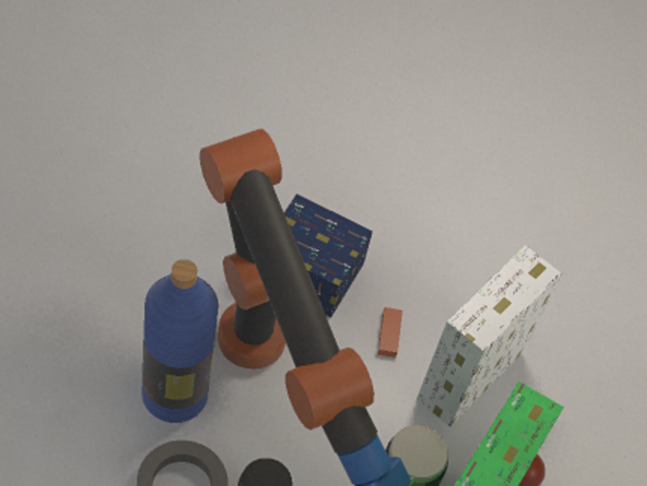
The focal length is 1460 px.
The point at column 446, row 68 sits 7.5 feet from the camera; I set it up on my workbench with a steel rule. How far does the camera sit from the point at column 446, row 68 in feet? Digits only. 7.5
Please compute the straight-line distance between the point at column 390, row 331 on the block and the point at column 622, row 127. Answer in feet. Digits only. 1.8
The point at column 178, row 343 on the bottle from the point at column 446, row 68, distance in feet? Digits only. 2.5
